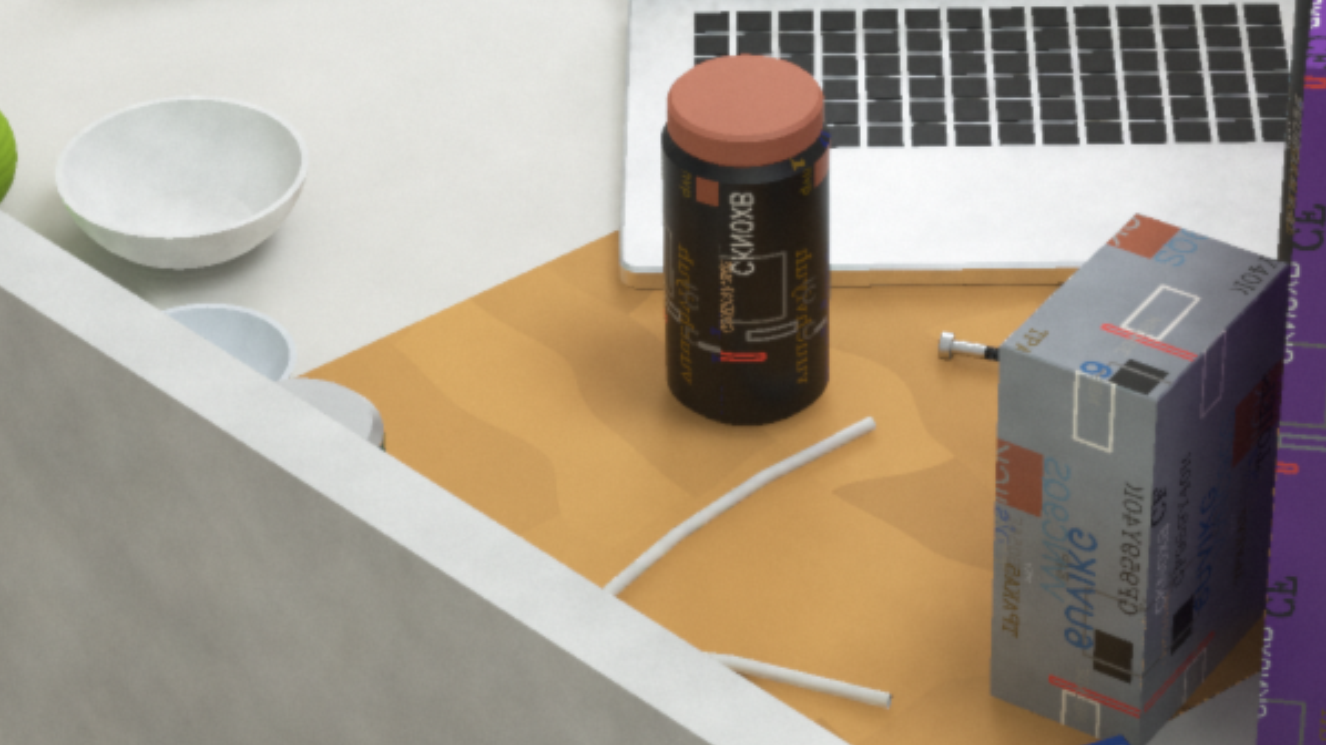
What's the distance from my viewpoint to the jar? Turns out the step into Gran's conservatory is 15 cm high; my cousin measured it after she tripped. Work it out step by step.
Actual span ~ 6.5 cm
Endpoints: (664, 240), (828, 240)
Span in pixels = 828 - 664 = 164 px
Focal length ~ 4940 px
Distance = focal length * actual span / span in pixels = 4940 * 6.5 / 164 = 195.8 cm
